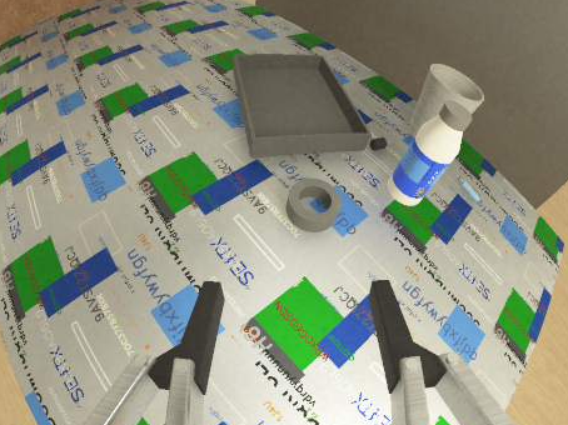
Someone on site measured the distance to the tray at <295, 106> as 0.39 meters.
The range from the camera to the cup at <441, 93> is 0.32 meters.
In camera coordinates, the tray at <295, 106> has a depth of 0.39 meters.
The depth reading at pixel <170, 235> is 0.27 meters.
